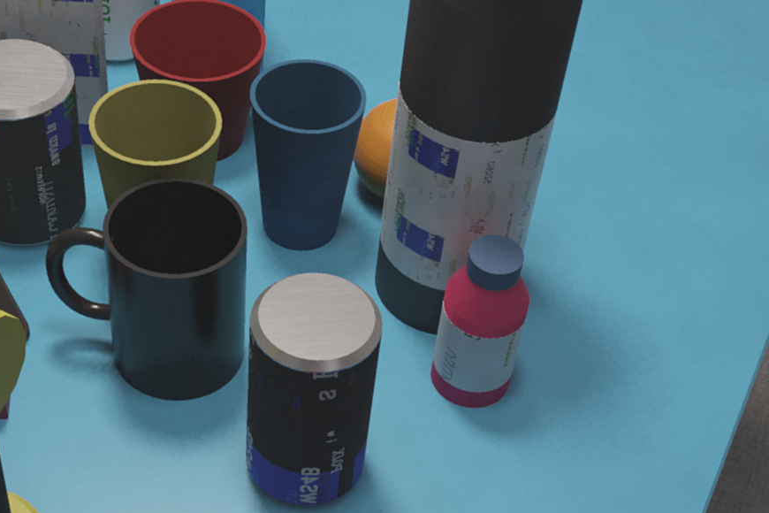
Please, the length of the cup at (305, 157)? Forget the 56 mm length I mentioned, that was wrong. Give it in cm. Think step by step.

Depth ≈ 85.6 cm
Opposite edges: (304, 59), (322, 245)
Size in the image = √((322 − 304)² + (245 − 59)²) = 187 px
Focal length ≈ 1370 px
Real size = depth × size in the image / focal length = 85.6 × 187 / 1370 = 11.7 cm
